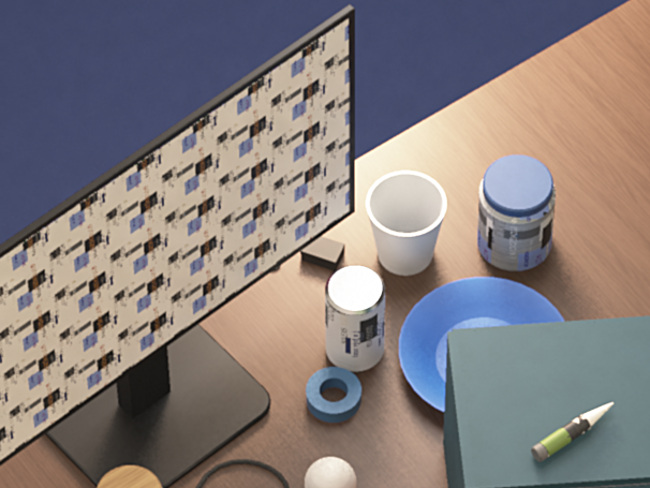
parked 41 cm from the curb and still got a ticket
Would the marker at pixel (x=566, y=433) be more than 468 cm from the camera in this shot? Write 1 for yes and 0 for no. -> 0
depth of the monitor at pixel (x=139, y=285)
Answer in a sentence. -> Relative to the camera, the monitor at pixel (x=139, y=285) sits at a depth of 380 cm.
